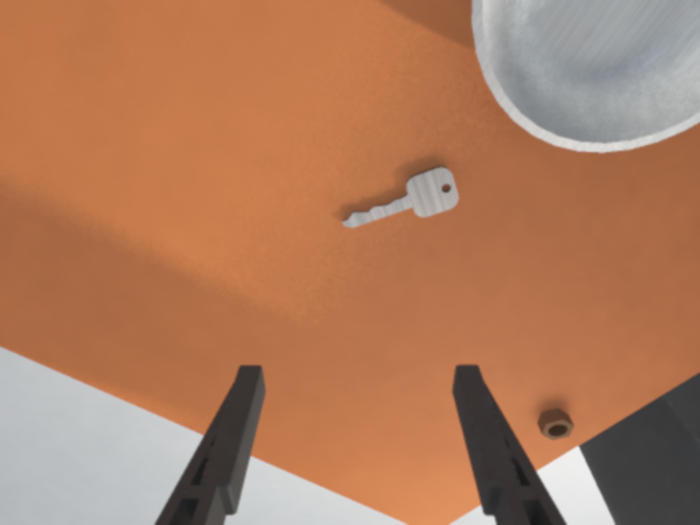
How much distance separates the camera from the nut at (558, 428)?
Approx. 0.252 m
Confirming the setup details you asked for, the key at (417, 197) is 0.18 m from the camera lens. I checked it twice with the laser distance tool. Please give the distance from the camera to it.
0.18 m
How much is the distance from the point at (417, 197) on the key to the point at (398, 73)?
Approx. 0.049 m
